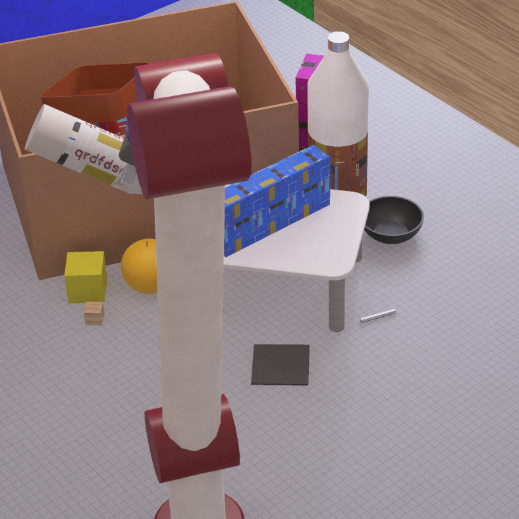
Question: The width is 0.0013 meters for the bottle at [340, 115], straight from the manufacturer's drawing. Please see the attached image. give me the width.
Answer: 0.0013 meters can't be right. It looks like about 0.09 meters.

